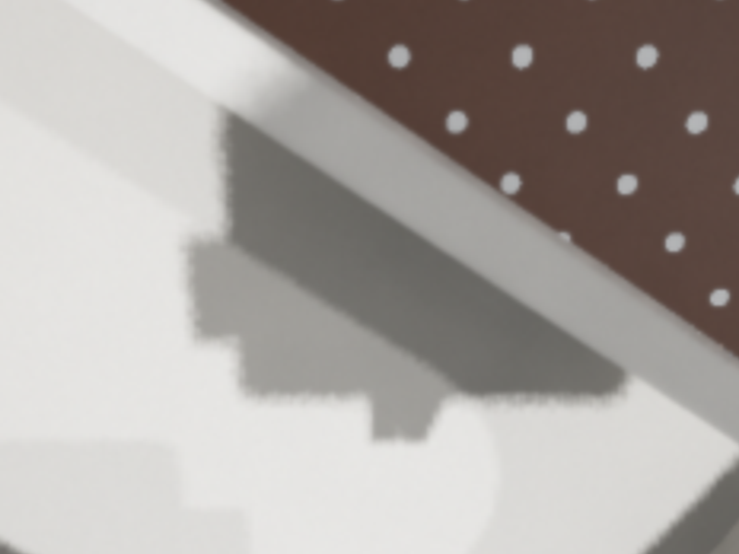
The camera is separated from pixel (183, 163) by 140 millimetres.
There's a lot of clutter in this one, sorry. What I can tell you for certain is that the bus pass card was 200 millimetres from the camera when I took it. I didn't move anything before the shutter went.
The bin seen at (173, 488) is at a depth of 157 millimetres.
